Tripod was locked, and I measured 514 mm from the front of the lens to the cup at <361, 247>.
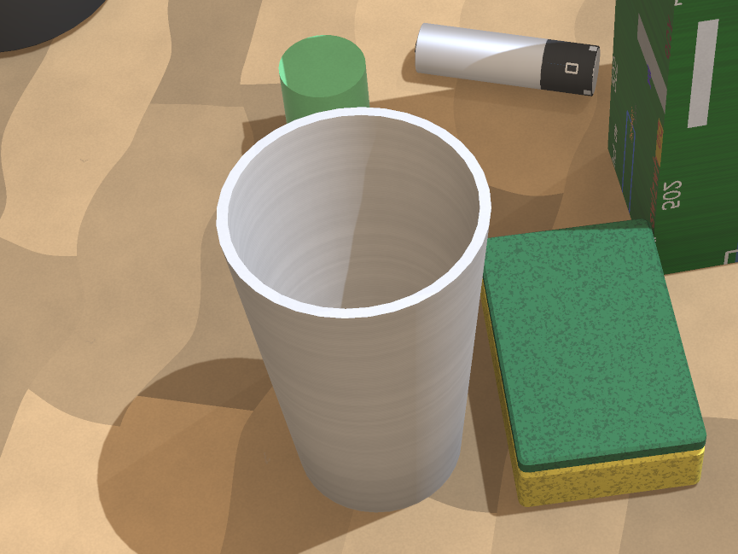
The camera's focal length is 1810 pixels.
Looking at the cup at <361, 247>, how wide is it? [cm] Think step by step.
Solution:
Distance from the camera = 51.4 cm (given)
Endpoints: (258, 348), (484, 264)
Size in the image = √((484 − 258)² + (348 − 264)²) = 241 px
Real size = distance from the camera × size in the image ÷ focal length = 51.4 × 241 ÷ 1810 = 6.8 cm
